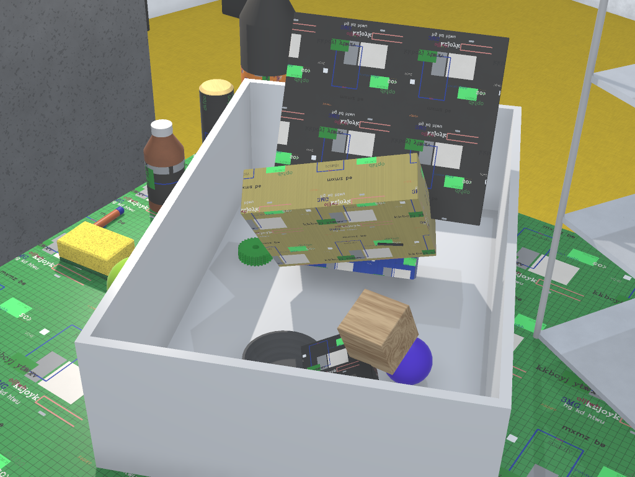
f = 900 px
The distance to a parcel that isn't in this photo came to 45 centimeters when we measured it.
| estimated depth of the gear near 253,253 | 122 centimeters |
